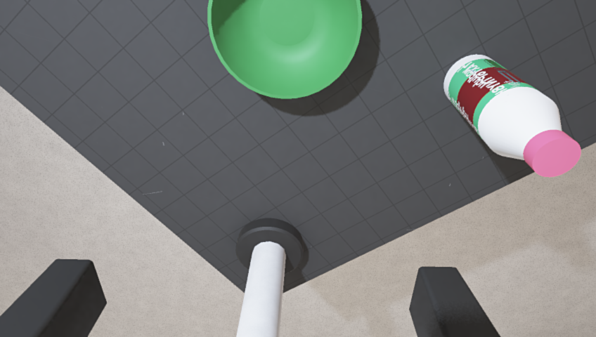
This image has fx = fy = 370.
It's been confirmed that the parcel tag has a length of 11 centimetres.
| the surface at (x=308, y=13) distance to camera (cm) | 34.9 |
